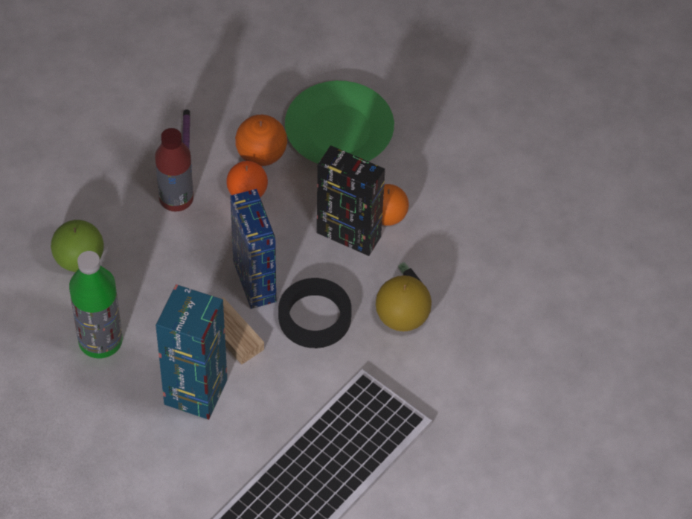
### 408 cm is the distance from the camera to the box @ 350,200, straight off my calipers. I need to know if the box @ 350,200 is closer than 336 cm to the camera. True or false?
false

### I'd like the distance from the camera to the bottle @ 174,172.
about 414 cm

